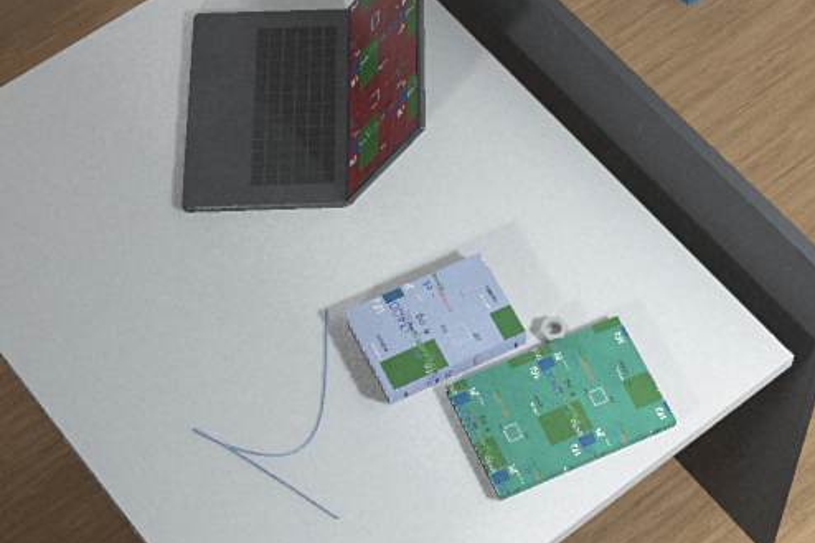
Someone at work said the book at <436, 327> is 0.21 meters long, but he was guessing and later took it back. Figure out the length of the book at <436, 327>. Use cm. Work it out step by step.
Distance from the camera ~ 240.2 cm
Endpoints: (364, 359), (504, 296)
Size in pixels = sqrt((504 - 364)**2 + (359 - 296)**2) = 154 px
Focal length ~ 1890 px
Actual size = distance from the camera * size in pixels / focal length = 240.2 * 154 / 1890 = 19.6 cm
